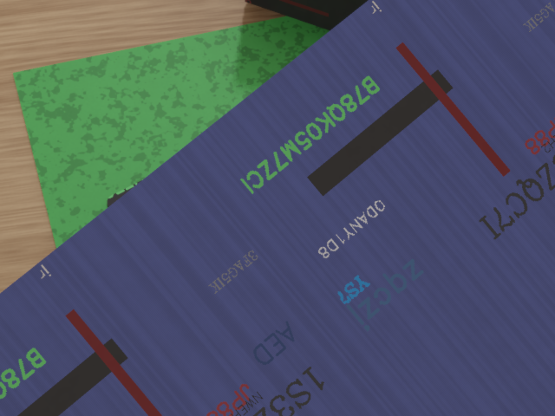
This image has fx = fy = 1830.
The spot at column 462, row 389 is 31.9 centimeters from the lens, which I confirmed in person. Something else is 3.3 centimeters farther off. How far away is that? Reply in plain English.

It works out to 35.2 centimeters.

